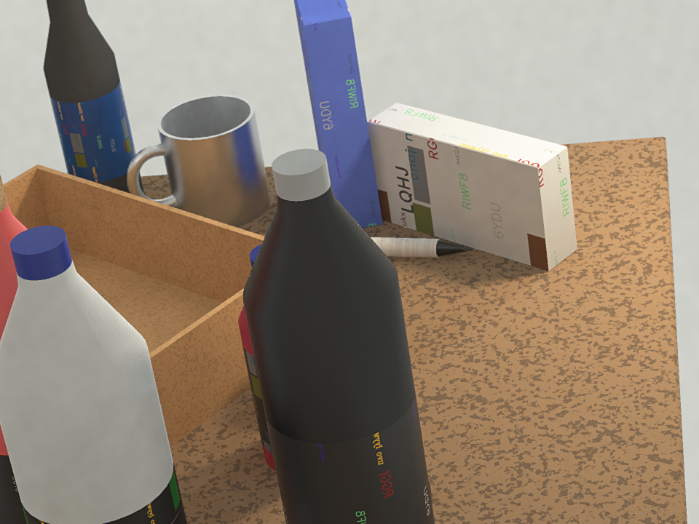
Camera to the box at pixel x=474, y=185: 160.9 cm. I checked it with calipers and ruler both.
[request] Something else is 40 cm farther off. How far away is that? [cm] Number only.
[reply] 200.9
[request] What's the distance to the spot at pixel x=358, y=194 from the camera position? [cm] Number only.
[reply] 168.1
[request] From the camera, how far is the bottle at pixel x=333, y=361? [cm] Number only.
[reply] 114.4
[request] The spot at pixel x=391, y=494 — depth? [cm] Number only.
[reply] 119.8
